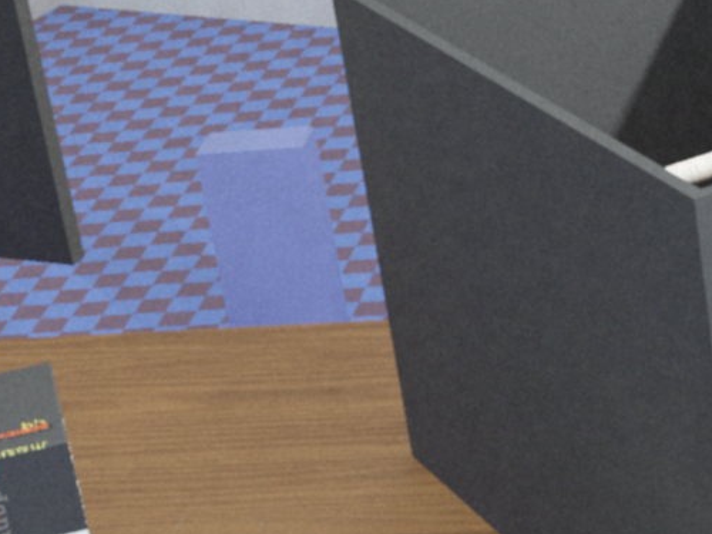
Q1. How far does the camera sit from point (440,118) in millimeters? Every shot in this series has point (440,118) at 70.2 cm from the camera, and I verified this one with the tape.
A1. 702

